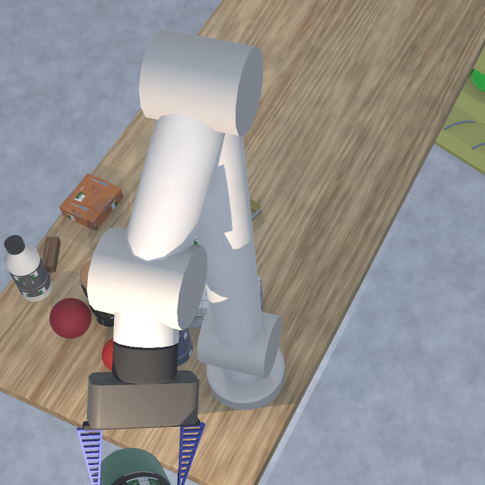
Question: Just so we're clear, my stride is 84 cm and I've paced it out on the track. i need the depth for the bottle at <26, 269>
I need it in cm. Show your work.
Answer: Real span ~ 5.3 cm
Edges: (11, 275), (41, 259)
Span in pixels = sqrt((41 - 11)**2 + (275 - 259)**2) = 34 px
Focal length ~ 950 px
Distance = focal length * real span / span in pixels = 950 * 5.3 / 34 = 148.1 cm
